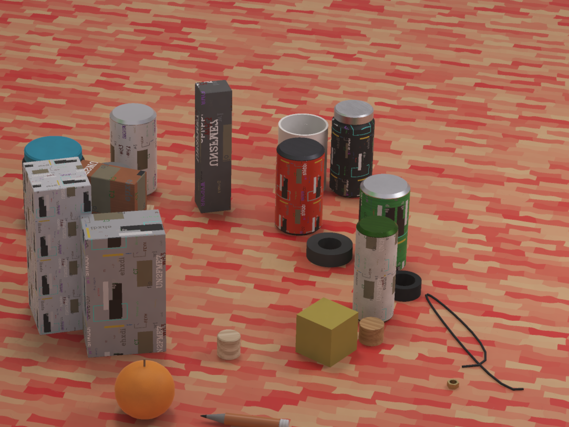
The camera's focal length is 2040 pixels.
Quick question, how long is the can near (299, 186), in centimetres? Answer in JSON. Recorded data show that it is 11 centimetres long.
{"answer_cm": 11}
